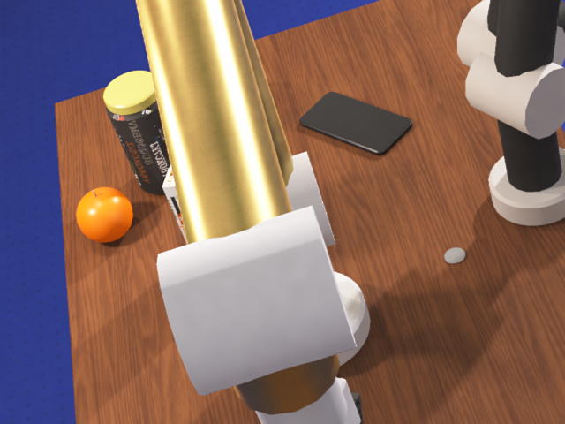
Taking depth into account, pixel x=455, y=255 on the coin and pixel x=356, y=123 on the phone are 0.9 feet apart.
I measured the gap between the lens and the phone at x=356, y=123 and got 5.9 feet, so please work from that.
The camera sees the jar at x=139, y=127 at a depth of 5.6 feet.
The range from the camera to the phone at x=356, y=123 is 5.9 feet.
